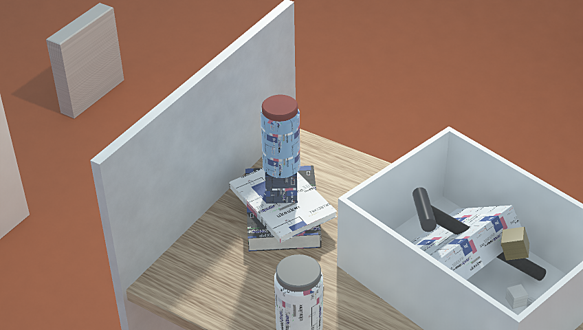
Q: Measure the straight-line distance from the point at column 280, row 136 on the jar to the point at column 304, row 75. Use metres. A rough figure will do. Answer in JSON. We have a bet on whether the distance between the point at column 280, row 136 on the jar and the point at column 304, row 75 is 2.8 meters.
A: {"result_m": 2}
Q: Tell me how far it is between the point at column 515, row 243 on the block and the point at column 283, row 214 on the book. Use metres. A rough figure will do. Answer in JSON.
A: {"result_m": 0.4}
